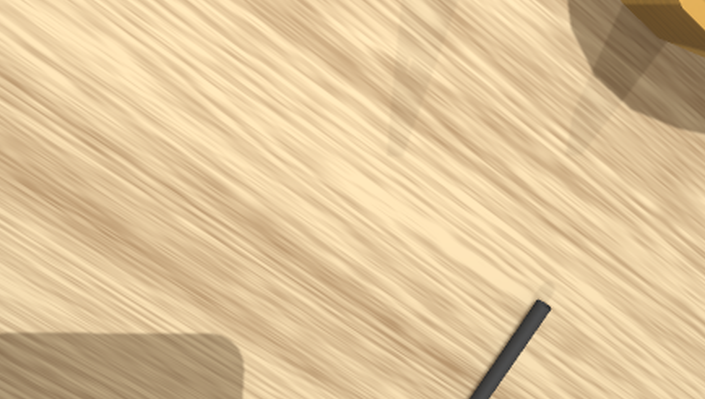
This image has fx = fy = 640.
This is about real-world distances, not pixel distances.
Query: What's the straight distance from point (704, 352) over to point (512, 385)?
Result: About 44 millimetres.
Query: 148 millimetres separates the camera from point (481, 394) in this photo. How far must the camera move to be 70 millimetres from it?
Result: 78 millimetres.
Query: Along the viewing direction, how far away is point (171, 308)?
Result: About 138 millimetres.
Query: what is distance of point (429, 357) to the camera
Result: About 148 millimetres.
